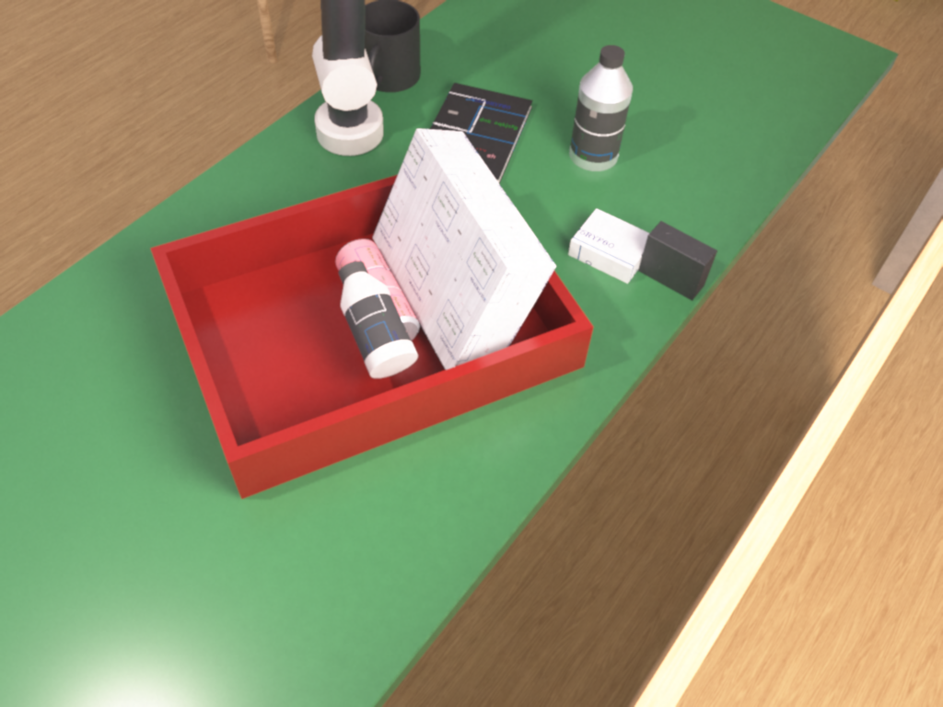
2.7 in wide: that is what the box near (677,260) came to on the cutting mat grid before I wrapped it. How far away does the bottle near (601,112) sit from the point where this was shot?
around 37.6 in
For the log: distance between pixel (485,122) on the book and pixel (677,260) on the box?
around 12 in
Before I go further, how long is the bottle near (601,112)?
around 5.6 in
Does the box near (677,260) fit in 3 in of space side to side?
yes
